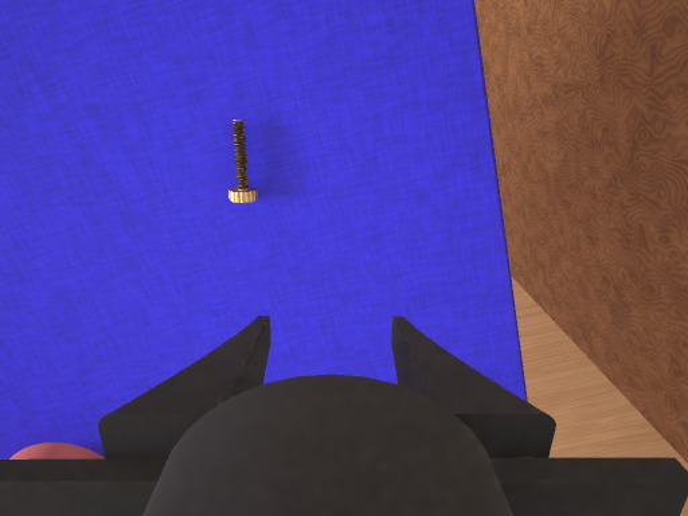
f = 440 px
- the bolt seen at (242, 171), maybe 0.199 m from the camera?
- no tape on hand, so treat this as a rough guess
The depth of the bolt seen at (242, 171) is 0.219 m.
